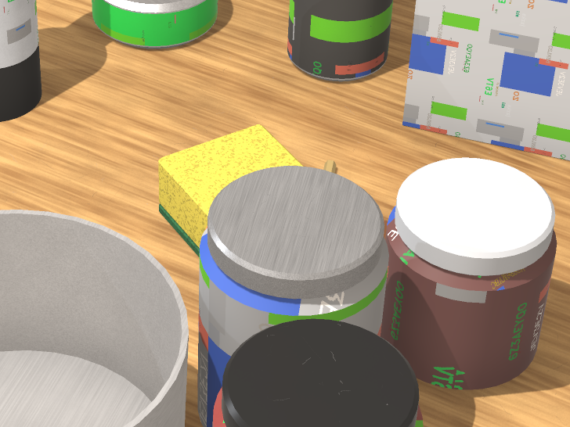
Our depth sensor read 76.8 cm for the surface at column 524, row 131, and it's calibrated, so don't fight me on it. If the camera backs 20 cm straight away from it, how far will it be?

96.8 cm

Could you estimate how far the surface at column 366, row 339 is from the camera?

50.6 cm

